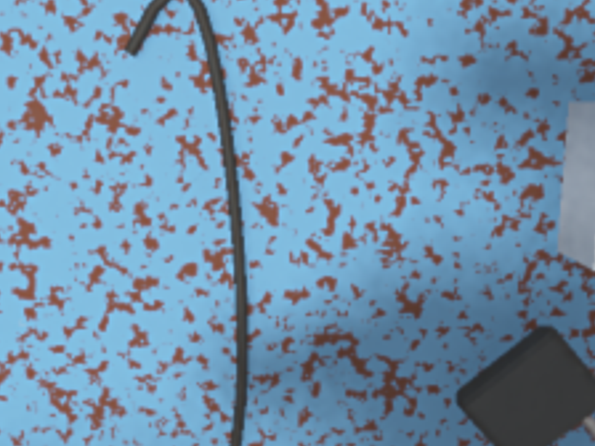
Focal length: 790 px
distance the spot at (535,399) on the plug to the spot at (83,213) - 6.4 inches
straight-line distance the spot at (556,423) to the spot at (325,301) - 3.5 inches
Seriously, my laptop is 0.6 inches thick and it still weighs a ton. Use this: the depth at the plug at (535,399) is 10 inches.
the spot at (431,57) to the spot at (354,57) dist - 0.9 inches
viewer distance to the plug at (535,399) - 10 inches
